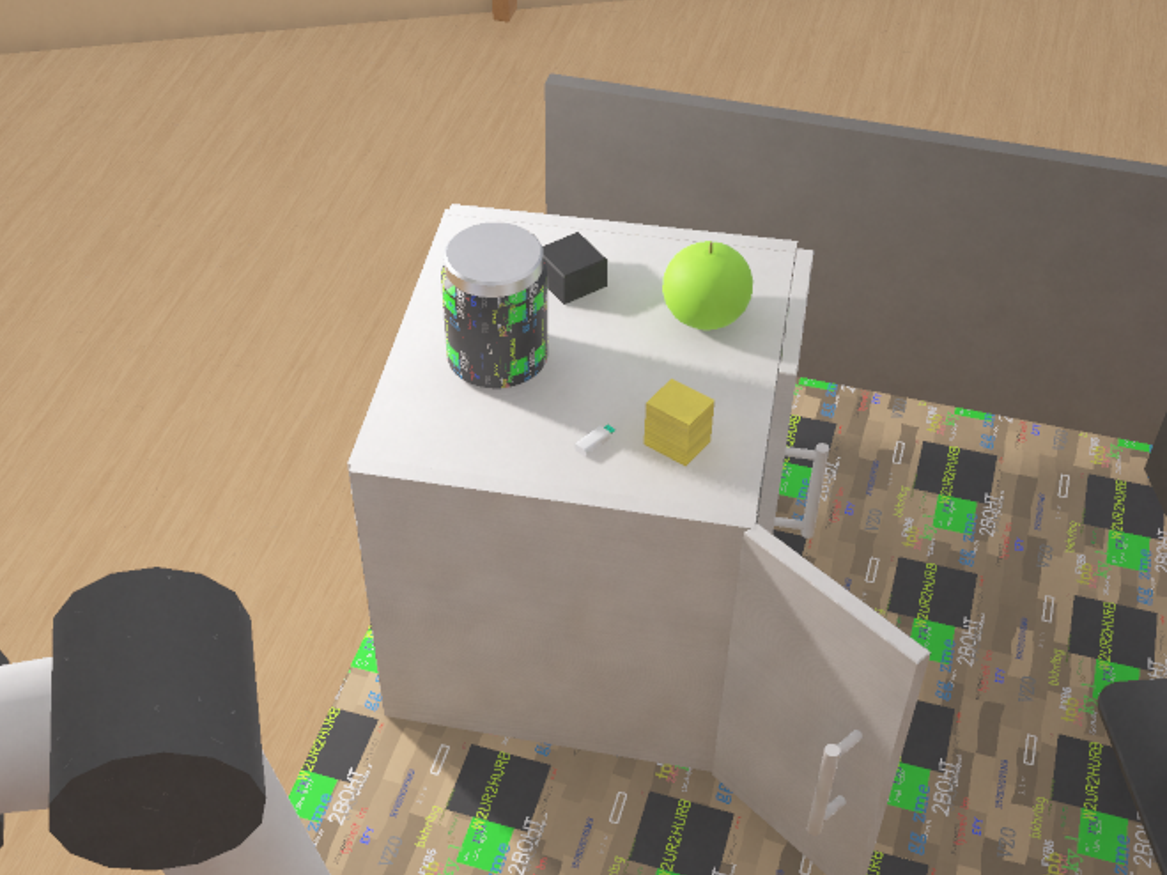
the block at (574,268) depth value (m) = 1.276
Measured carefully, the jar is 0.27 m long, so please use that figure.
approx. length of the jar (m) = 0.27
